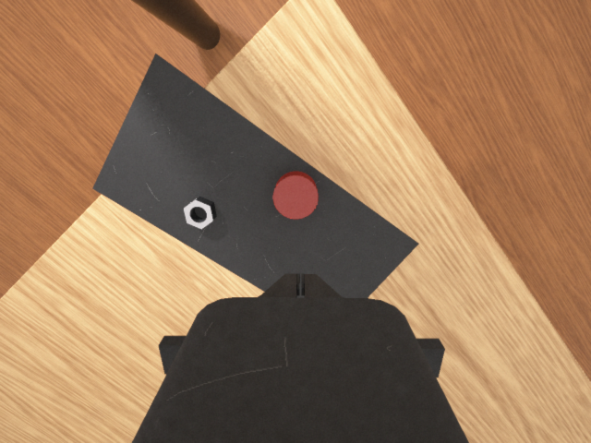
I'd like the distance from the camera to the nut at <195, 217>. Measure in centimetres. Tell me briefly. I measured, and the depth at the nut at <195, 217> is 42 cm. Depth: 42 cm.
